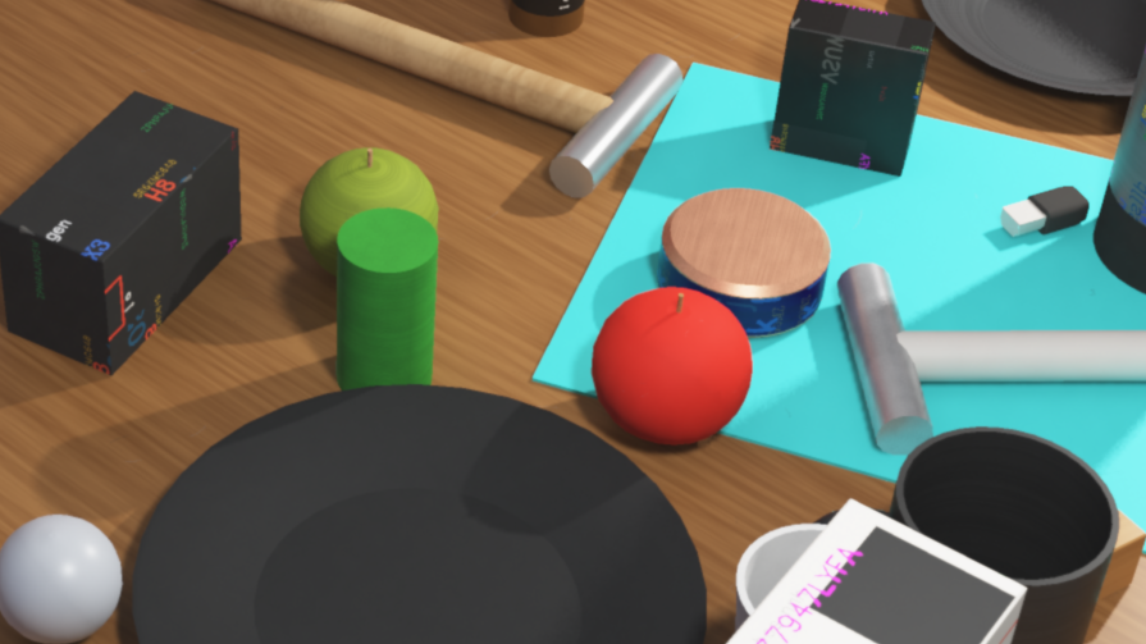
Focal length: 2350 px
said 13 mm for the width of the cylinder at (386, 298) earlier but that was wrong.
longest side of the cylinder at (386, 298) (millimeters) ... 86
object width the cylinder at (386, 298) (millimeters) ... 46
